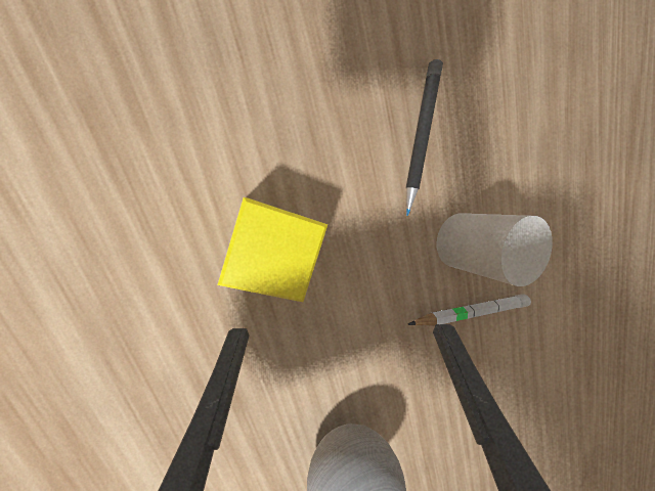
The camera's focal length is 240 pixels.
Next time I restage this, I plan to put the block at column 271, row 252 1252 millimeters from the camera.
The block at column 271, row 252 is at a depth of 98 millimeters.
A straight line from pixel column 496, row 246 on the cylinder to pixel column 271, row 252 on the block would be 116 millimeters long.
